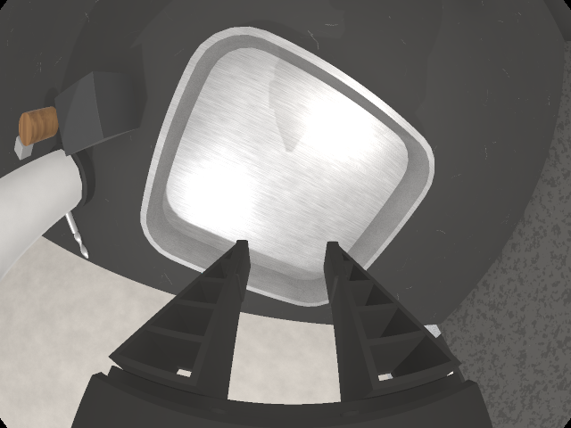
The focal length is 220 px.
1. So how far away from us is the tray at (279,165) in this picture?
The z-distance from the camera to the tray at (279,165) is 20.1 centimeters.
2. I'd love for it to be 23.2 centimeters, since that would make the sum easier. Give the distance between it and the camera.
The camera is separated from the tray at (279,165) by 20.1 centimeters.
